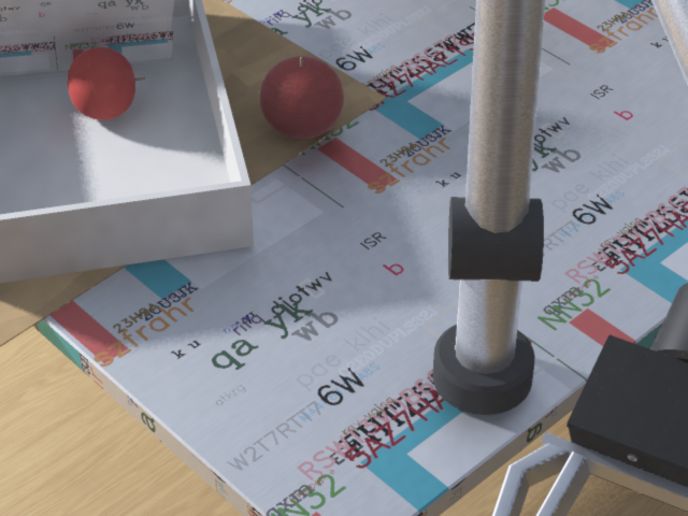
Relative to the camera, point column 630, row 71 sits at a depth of 1.675 metres.
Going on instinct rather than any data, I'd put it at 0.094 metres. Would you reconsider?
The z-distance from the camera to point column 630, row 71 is 1.675 metres.
